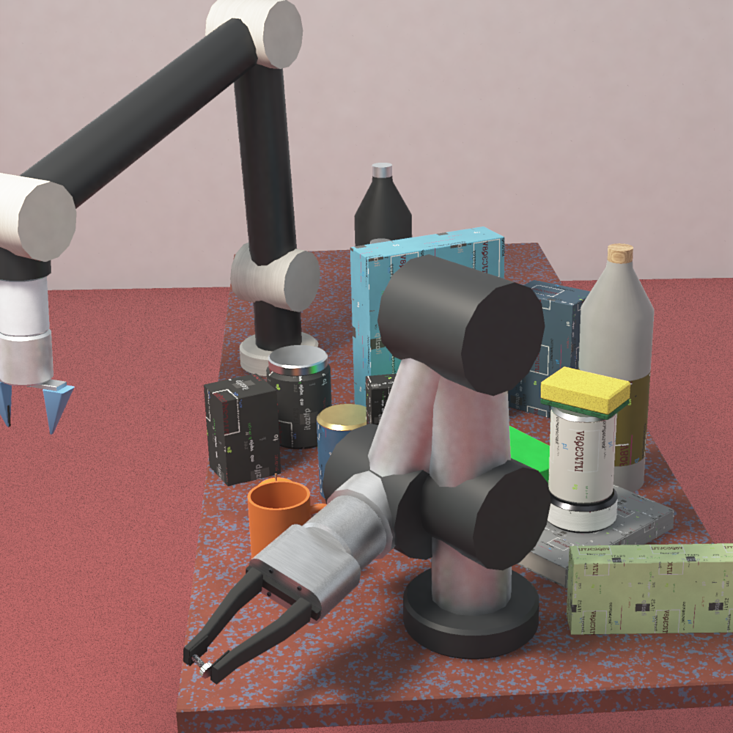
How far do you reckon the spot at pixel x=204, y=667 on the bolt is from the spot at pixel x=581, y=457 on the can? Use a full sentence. Between the spot at pixel x=204, y=667 on the bolt and the spot at pixel x=581, y=457 on the can, the distance is 0.53 m.
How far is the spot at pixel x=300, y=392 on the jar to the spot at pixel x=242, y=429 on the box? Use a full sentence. As the crow flies, the spot at pixel x=300, y=392 on the jar to the spot at pixel x=242, y=429 on the box is 0.11 m.
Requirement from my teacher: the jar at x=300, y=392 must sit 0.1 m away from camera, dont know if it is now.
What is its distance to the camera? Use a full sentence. Measured from the camera, the jar at x=300, y=392 is 1.79 m away.
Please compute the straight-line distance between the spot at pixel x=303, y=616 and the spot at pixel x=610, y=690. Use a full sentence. The direct distance between the spot at pixel x=303, y=616 and the spot at pixel x=610, y=690 works out to 0.32 m.
